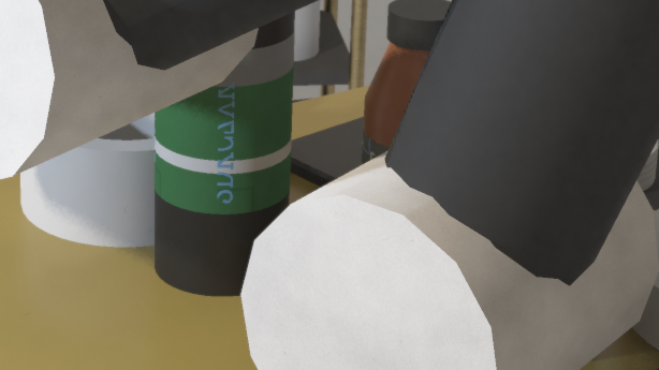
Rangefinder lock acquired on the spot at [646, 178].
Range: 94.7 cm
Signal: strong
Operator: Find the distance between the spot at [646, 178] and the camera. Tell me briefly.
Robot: 94.7 cm from the camera.
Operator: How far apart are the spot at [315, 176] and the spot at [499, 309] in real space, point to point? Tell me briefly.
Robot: 35.3 cm
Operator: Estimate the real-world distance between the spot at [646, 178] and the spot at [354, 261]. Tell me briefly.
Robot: 36.8 cm
